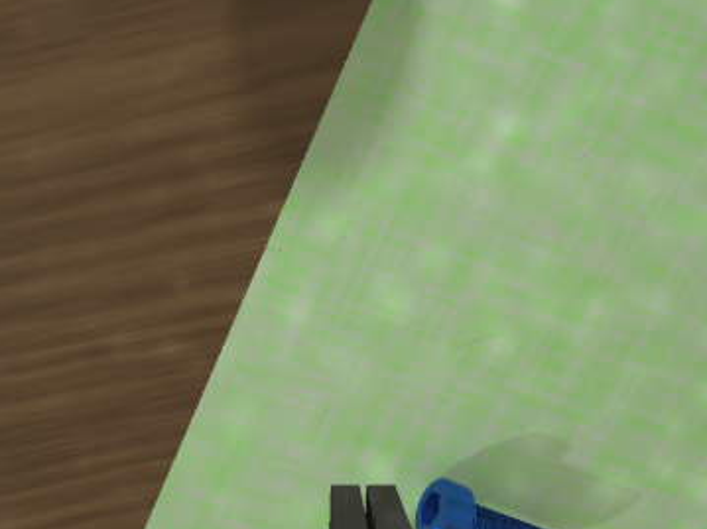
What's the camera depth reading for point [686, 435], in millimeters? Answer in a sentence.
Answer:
I'd estimate 281 millimeters.
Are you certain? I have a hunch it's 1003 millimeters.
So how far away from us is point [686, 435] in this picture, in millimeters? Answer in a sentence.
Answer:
The camera is 281 millimeters from point [686, 435].
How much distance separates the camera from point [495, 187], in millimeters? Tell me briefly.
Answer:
242 millimeters from the camera.
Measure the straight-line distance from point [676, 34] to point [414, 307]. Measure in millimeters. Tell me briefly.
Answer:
Close to 91 millimeters.
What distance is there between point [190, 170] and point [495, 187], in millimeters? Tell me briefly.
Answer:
Somewhere around 76 millimeters.
